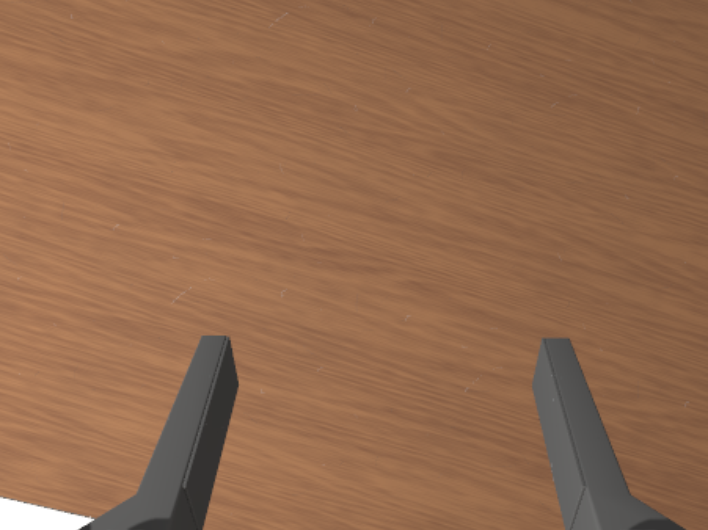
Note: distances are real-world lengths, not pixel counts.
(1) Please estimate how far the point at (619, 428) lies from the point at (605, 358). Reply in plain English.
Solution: Just about 4.7 centimetres.
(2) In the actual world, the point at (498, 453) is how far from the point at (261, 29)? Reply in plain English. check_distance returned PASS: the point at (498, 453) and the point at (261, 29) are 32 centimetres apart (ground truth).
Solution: It comes to 32 centimetres.
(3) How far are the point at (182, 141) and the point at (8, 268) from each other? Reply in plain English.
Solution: I get 13.2 centimetres.
